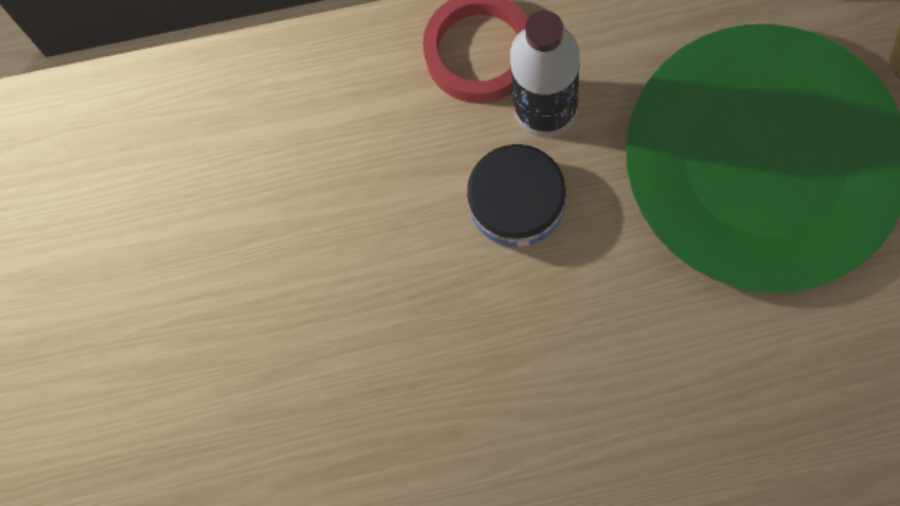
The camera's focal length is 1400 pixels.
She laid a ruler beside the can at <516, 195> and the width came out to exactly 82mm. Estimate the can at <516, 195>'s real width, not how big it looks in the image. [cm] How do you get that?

Physical size = 8.2 cm (from the question)
No estimate is needed, so the answer is 8.2 cm.
